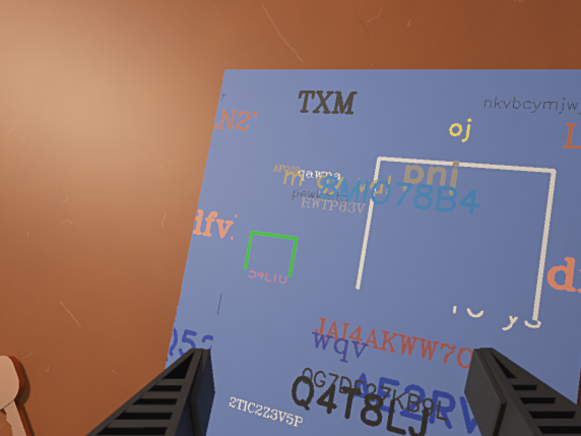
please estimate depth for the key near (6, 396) 225 millimetres.
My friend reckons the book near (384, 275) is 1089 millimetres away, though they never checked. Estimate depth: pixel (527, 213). 148 millimetres.
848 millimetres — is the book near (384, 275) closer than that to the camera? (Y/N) Y.
